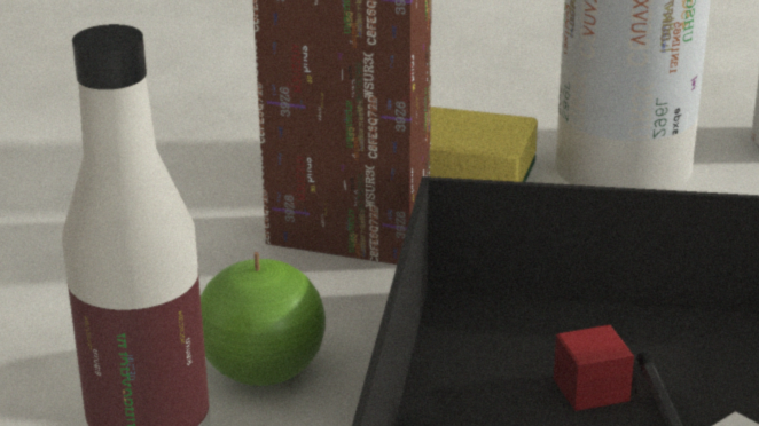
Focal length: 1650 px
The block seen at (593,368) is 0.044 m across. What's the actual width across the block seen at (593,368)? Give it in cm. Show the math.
Physical size = 4.4 cm (given)
Answer: 4.4 cm
